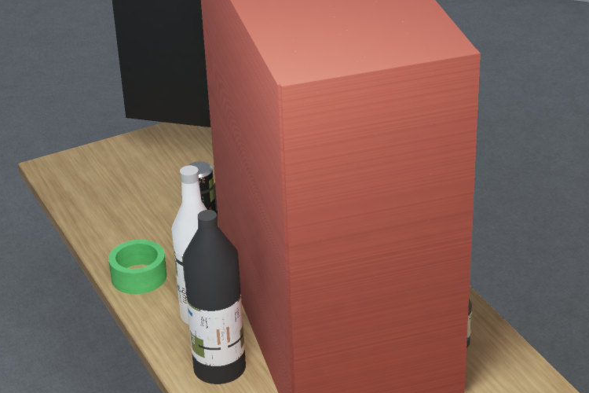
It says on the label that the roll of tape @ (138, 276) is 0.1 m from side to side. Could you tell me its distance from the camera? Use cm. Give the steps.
Actual span = 10.0 cm (given)
Edges: (110, 270), (165, 263)
Span in the image = √((165 − 110)² + (270 − 263)²) = 55 px
Focal length ≈ 1390 px
Distance = focal length × actual span / span in the image = 1390 × 10.0 / 55 = 252.7 cm
